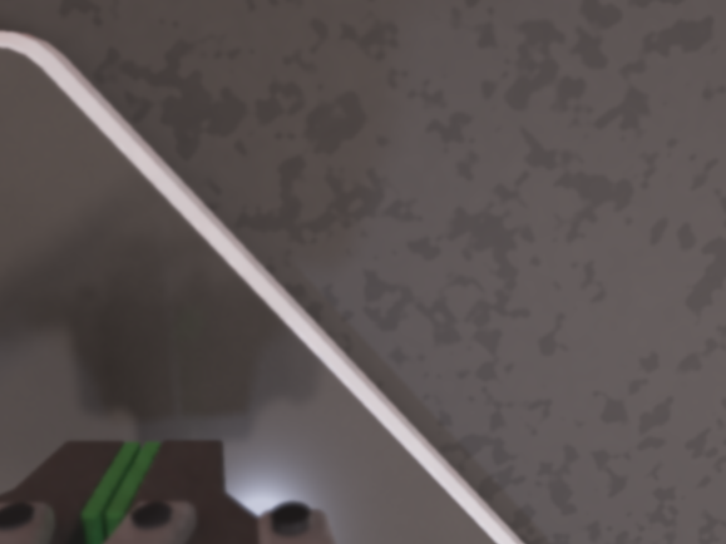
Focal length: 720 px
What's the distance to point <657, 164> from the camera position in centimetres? 12.4 centimetres
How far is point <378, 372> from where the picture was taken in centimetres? 13.1 centimetres
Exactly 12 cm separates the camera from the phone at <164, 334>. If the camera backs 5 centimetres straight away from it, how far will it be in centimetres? 17 centimetres
